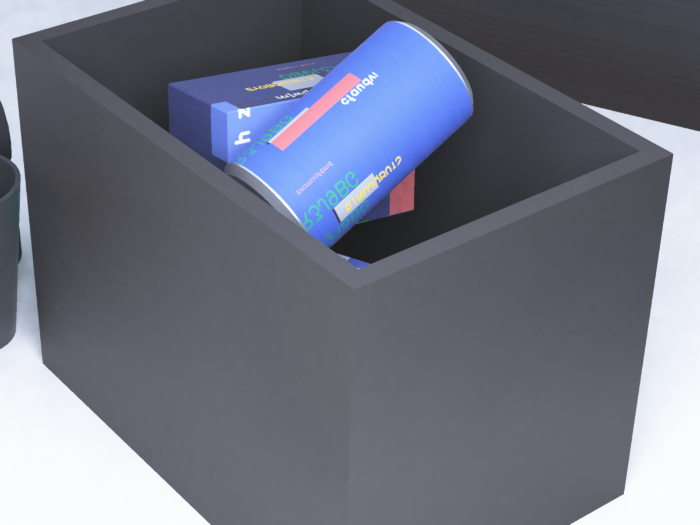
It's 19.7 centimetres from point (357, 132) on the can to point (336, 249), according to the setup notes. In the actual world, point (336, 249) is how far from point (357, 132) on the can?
19.7 centimetres
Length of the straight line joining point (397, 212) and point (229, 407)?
12.2 centimetres
